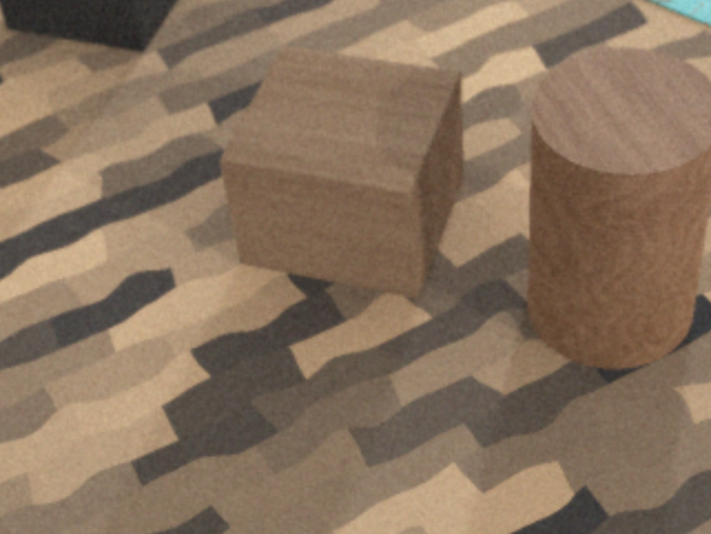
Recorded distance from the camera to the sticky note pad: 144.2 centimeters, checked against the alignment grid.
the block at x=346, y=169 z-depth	28.7 centimeters
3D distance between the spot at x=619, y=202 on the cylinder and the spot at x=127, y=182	12.8 centimeters
